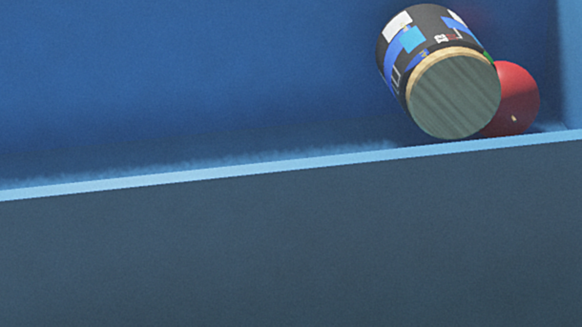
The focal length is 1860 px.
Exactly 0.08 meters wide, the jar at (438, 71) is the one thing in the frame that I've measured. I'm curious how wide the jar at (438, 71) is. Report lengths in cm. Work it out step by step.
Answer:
True size = 8.0 cm, as given
There's nothing to calculate: the width is 8.0 cm.
